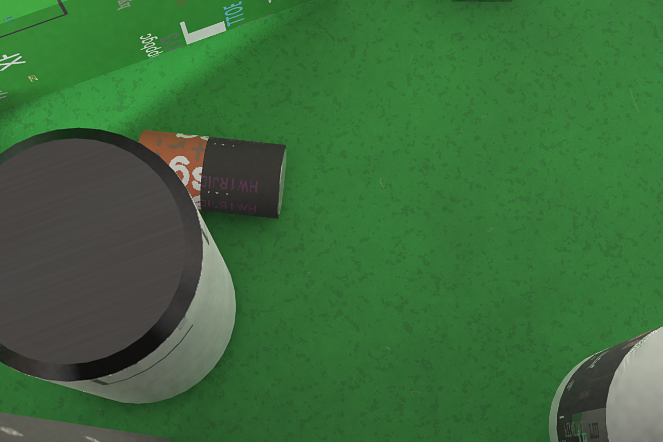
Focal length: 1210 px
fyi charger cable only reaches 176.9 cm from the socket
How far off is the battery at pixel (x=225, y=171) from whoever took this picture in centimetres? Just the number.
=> 40.8
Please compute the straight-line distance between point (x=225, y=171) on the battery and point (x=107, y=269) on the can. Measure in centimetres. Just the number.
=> 11
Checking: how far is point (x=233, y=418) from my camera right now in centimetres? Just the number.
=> 41.7
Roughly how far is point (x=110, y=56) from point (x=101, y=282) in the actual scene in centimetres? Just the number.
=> 14.5
